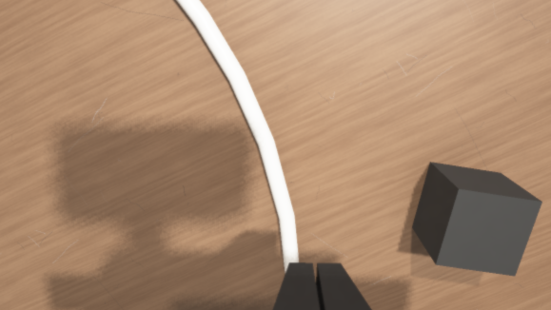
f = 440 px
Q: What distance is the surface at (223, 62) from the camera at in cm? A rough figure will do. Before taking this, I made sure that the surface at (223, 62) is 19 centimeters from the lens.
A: 19 centimeters
